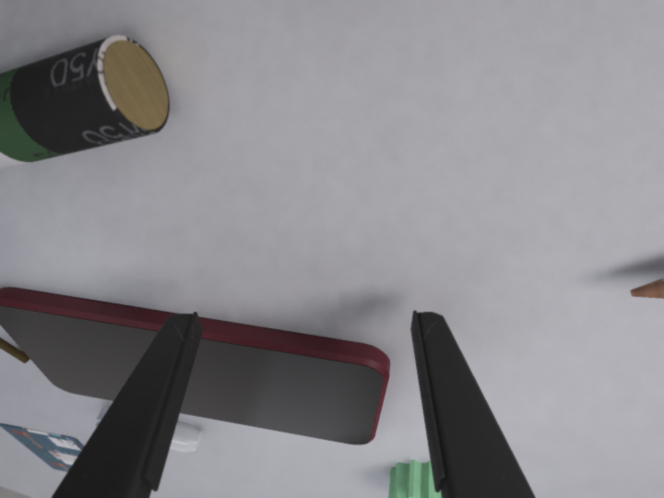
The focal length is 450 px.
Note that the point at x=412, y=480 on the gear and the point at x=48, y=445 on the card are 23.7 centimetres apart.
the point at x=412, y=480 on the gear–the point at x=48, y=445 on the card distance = 23.7 centimetres
